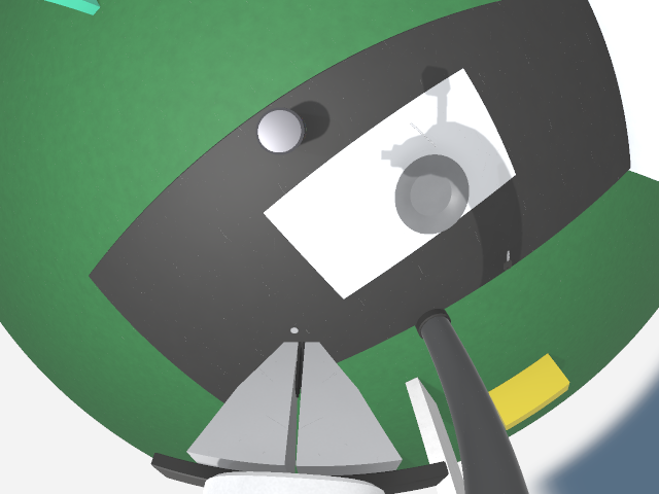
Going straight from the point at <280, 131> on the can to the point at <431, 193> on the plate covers 12.4 inches.
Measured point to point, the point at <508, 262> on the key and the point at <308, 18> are 45.6 inches apart.
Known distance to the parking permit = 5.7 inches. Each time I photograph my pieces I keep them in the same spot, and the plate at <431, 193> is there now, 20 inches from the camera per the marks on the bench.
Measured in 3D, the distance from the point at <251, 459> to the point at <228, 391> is 33.5 inches.
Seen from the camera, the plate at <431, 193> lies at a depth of 20 inches.
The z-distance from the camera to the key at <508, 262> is 23.4 inches.
